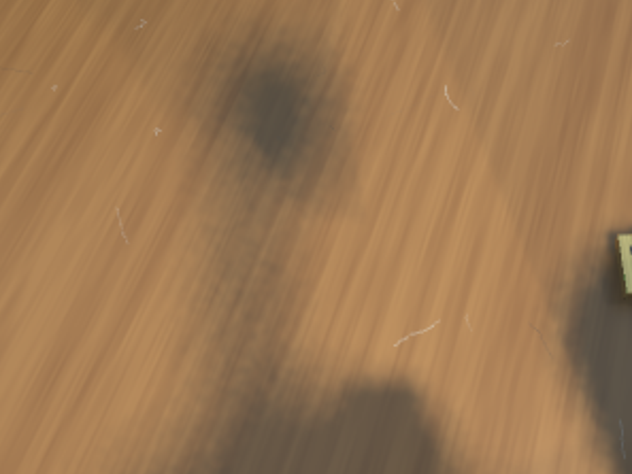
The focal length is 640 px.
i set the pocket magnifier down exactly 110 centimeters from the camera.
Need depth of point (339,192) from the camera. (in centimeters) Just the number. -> 22.4
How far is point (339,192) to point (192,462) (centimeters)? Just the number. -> 9.6
